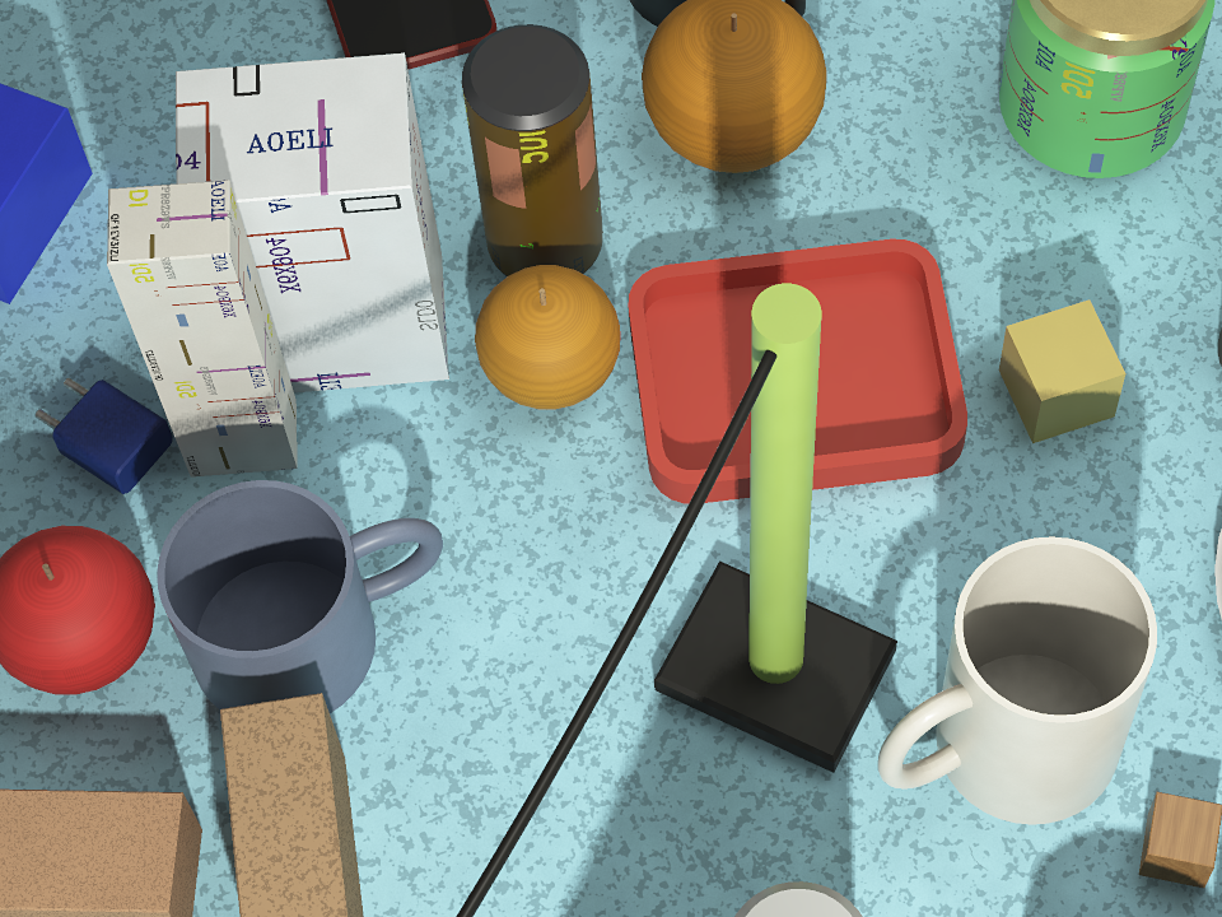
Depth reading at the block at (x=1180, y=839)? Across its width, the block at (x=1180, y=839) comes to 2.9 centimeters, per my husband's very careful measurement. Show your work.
Actual span = 2.9 cm (given)
Endpoints: (1144, 833), (1215, 846)
Apparent span = √((1215 - 1144)² + (846 - 833)²) = 72 px
Focal length ≈ 2750 px
Depth = focal length × actual span / apparent span = 2750 × 2.9 / 72 = 110.8 cm
